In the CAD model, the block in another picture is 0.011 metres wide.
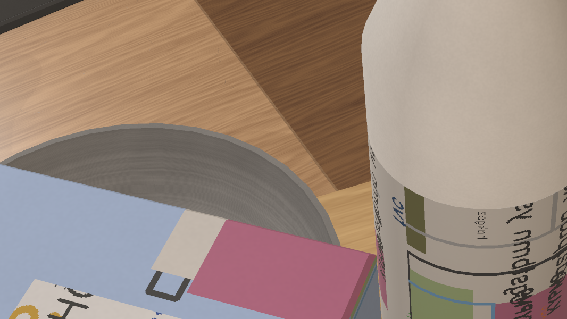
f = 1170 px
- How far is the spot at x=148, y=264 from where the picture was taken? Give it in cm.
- Looks like 17.2 cm.
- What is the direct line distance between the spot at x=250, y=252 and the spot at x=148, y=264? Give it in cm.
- My estimate is 1.5 cm.
